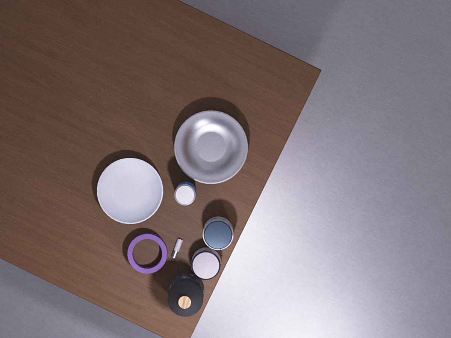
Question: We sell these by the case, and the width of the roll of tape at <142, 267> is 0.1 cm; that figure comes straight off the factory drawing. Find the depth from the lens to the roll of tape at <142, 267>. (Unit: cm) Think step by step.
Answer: 0.1 cm can't be right, so I'll go by the picture.
Actual size ~ 9.9 cm
Opposite edges: (130, 244), (165, 262)
Size in the image = sqrt((165 - 130)**2 + (262 - 244)**2) = 39 px
Focal length ~ 1990 px
Depth = focal length * actual size / size in the image = 1990 * 9.9 / 39 = 505.2 cm
